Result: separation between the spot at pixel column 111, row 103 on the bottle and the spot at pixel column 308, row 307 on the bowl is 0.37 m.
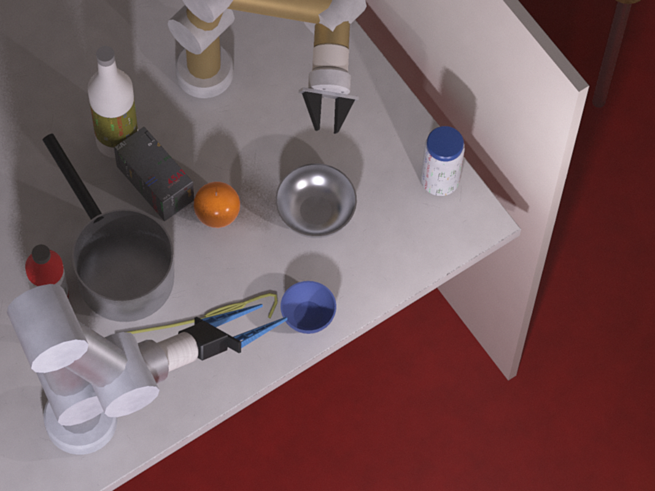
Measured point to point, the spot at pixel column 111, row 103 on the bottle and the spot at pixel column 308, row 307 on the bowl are 0.37 m apart.
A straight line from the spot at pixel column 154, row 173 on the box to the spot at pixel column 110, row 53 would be 0.2 m long.
